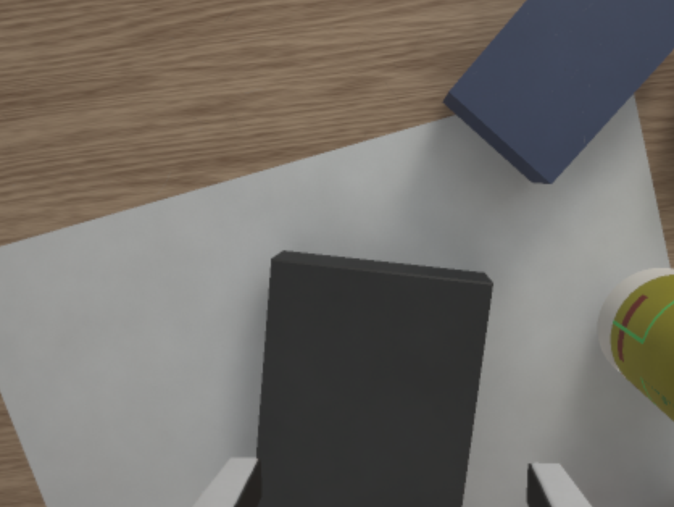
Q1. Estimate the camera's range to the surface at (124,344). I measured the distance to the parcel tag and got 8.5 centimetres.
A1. 25.4 centimetres

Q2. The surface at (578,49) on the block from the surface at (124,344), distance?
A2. 22.8 centimetres

